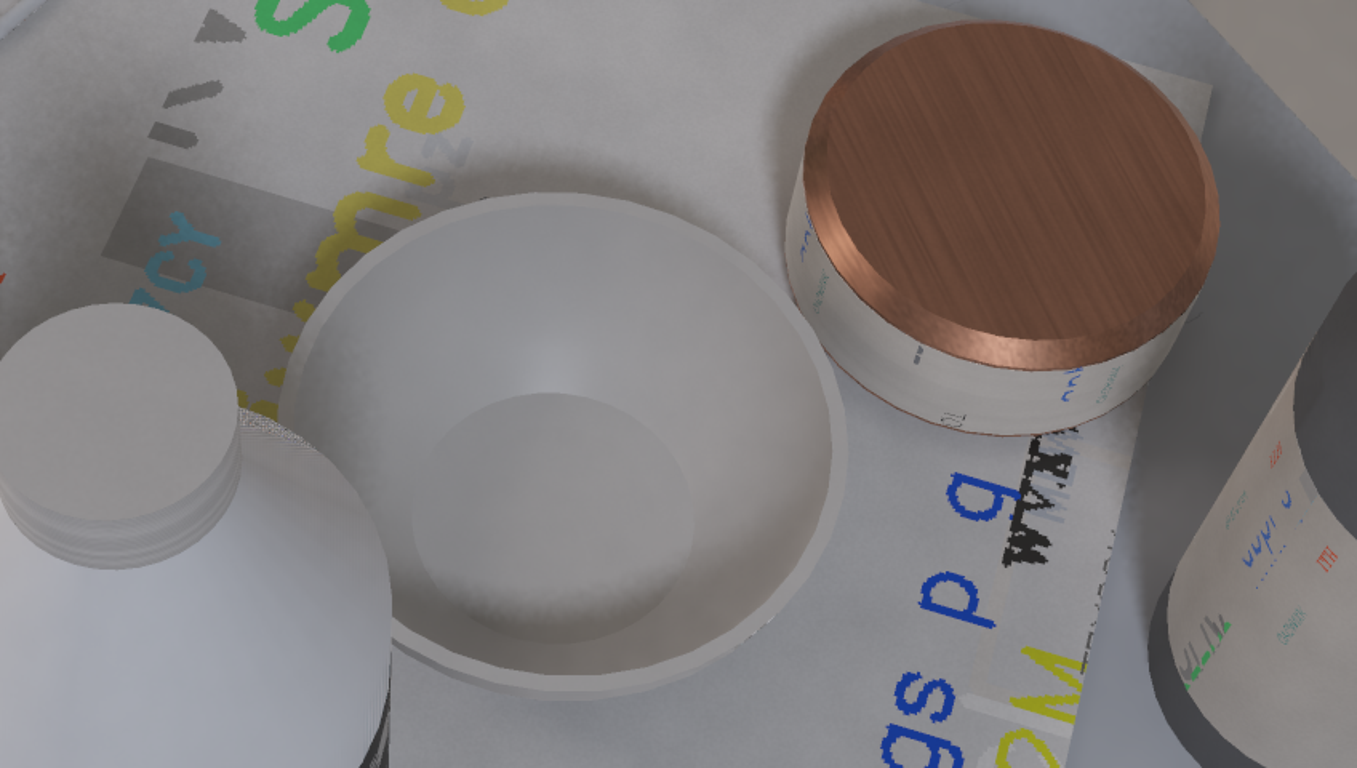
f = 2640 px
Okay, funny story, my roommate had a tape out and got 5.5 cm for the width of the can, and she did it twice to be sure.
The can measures 5.5 cm across.
